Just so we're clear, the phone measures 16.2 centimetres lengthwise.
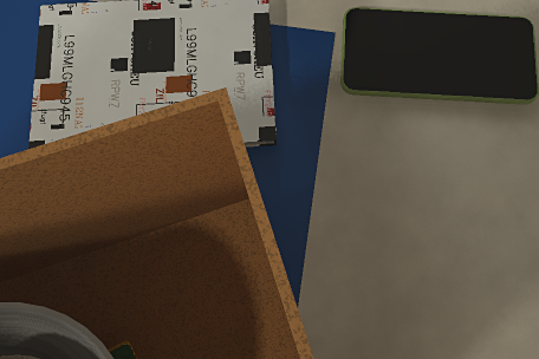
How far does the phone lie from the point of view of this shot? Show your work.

True size ≈ 16.2 cm (given)
Edge pixels: (342, 50), (536, 61)
Apparent size = √((536 − 342)² + (61 − 50)²) = 194 px
Focal length ≈ 600 px
Depth = focal length × true size / apparent size = 600 × 16.2 / 194 = 50.1 cm
